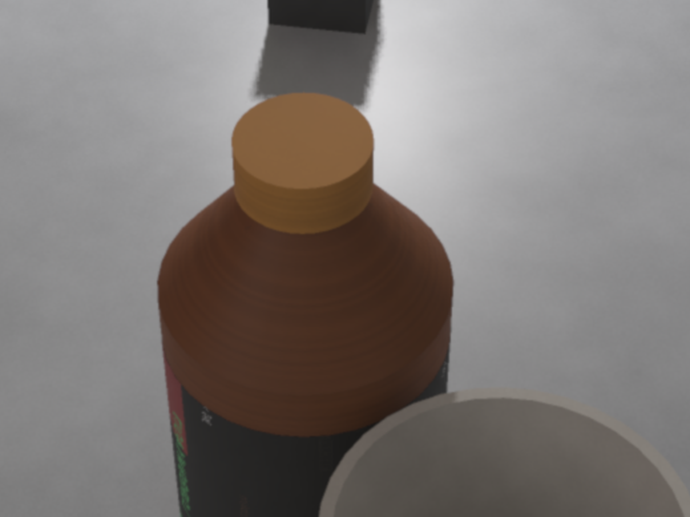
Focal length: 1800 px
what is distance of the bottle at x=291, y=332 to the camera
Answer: 38.3 cm
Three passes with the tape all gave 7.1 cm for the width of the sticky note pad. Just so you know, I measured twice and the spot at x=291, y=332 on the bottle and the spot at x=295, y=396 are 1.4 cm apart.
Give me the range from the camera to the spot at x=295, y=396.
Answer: 38.4 cm
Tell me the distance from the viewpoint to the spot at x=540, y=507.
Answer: 41.2 cm
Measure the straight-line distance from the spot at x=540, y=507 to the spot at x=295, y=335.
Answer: 7.5 cm
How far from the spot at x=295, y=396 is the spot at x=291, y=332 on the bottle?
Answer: 1.4 cm
